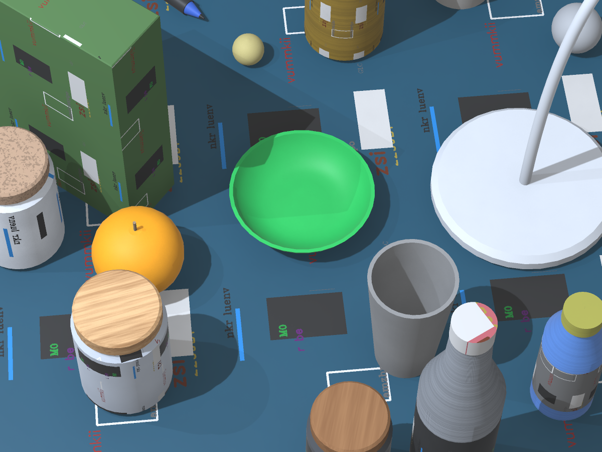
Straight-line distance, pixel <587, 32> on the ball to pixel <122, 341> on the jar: 0.5 m.
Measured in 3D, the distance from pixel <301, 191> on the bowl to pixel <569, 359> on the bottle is 0.29 m.
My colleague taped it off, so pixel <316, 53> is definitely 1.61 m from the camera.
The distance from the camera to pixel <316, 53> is 1.61 m.
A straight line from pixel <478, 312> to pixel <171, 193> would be 0.4 m long.
